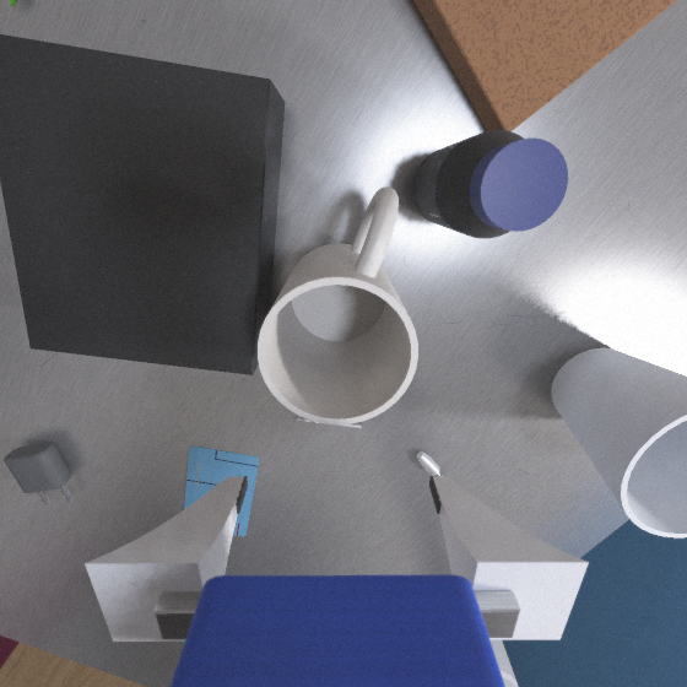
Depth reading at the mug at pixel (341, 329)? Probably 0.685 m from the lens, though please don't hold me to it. approx. 0.257 m
